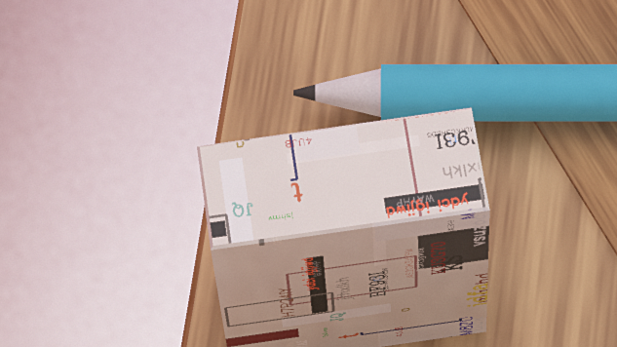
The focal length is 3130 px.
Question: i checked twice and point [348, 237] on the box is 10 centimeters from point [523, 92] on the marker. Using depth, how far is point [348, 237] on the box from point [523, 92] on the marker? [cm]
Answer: 10 centimeters

